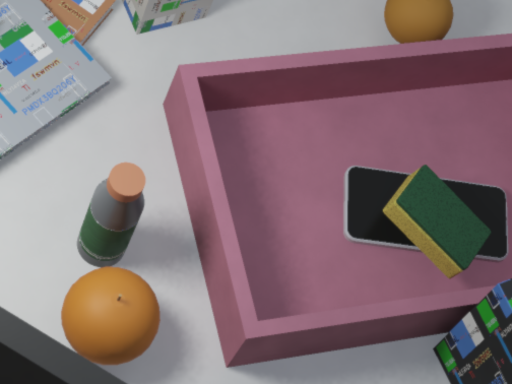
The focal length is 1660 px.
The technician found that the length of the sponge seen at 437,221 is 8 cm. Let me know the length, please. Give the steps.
Physical size ≈ 8.0 cm (given)
Answer: 8.0 cm
